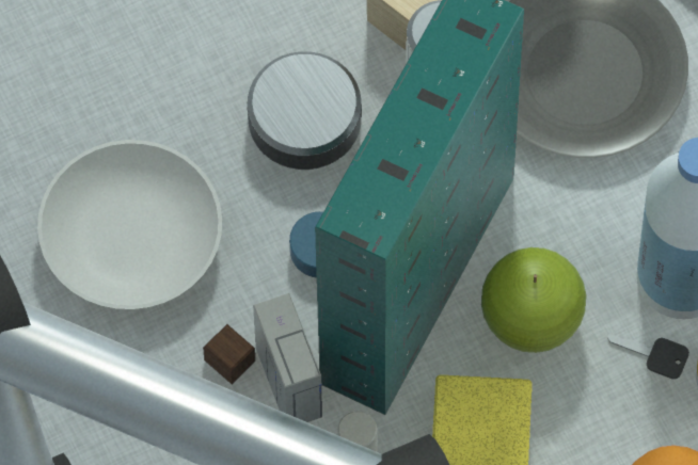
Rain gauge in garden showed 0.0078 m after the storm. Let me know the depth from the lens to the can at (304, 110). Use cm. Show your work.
Real size ≈ 8.4 cm
Edge pixels: (248, 110), (361, 110)
Size in pixels = 361 - 248 = 113 px
Focal length ≈ 5070 px
Depth = focal length * real size / size in pixels = 5070 * 8.4 / 113 = 376.9 cm
